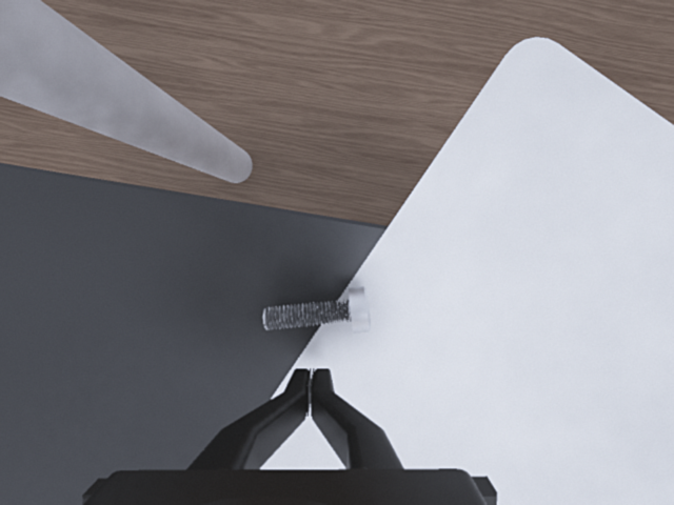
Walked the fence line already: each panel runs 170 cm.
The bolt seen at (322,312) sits 15 cm from the camera.
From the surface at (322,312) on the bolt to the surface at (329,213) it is 65 cm.
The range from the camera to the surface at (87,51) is 28 cm.
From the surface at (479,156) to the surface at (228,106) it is 78 cm.
